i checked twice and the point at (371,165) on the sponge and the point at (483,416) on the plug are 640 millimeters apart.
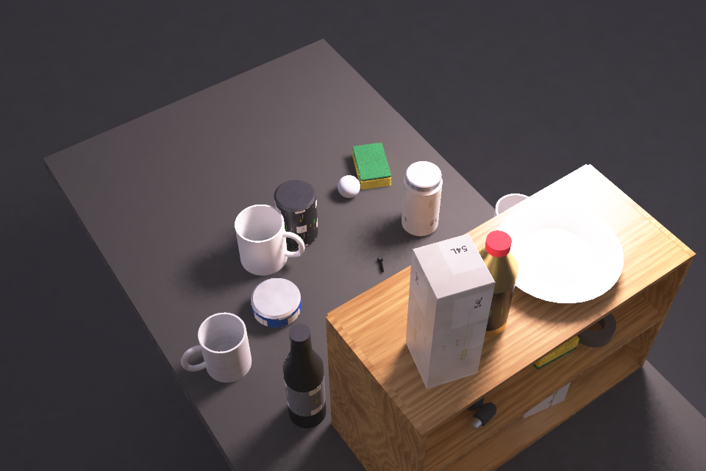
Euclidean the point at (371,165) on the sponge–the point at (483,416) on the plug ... 640 millimeters.
